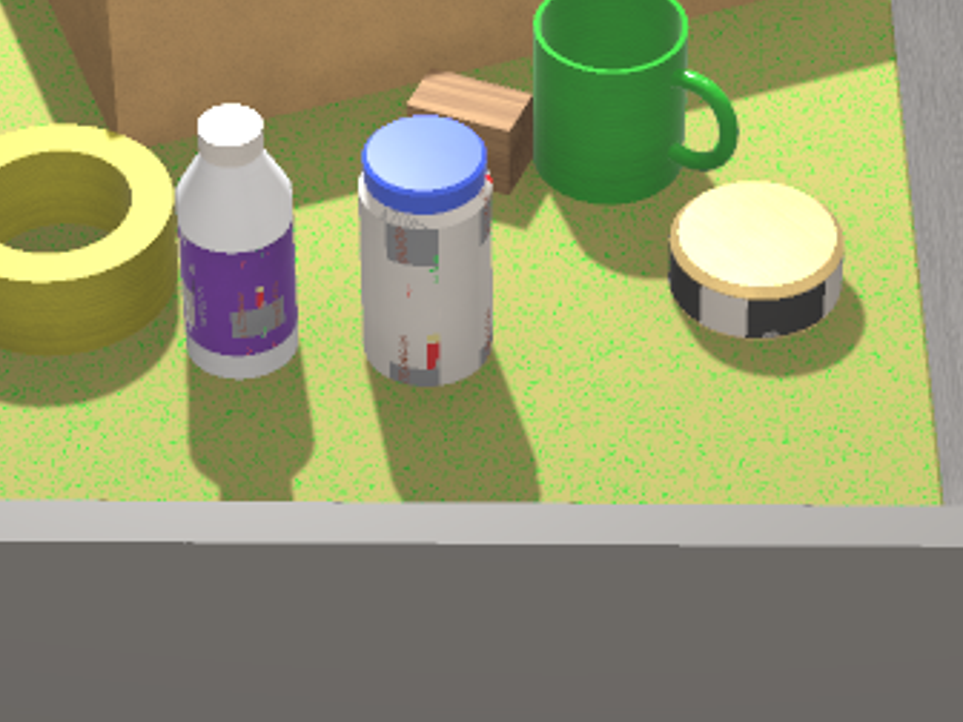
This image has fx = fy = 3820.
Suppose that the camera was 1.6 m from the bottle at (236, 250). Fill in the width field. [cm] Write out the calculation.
Distance from the camera ≈ 160.0 cm (given)
Edge pixels: (178, 244), (293, 237)
Span in the image = √((293 - 178)² + (244 - 237)²) = 115 px
Real span = distance from the camera × span in the image / focal length = 160.0 × 115 / 3820 = 4.8 cm
